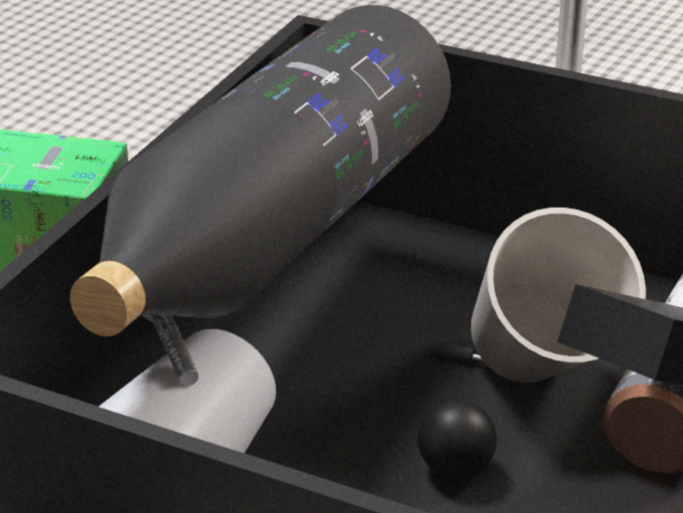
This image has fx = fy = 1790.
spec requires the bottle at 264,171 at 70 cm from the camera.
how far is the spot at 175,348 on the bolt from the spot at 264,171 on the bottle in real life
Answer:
The distance is about 9.7 cm.
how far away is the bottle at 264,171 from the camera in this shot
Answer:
The bottle at 264,171 sits about 85.3 cm away.
